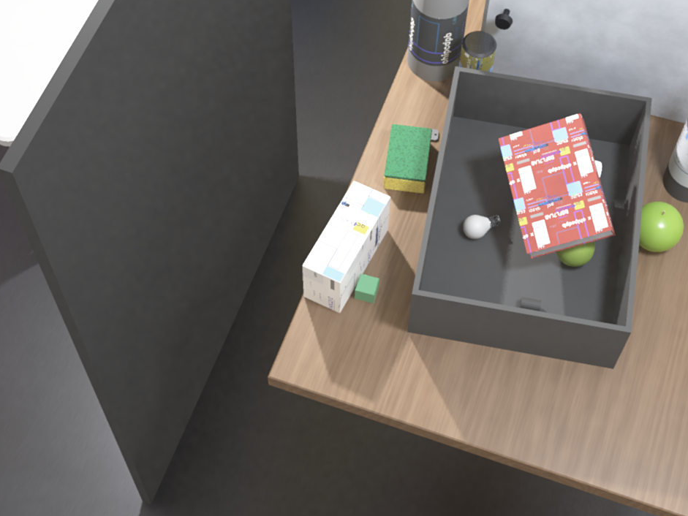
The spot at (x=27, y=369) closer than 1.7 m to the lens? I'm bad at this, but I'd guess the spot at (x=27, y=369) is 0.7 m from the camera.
No
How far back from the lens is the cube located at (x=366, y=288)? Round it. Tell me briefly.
Roughly 1.8 m.
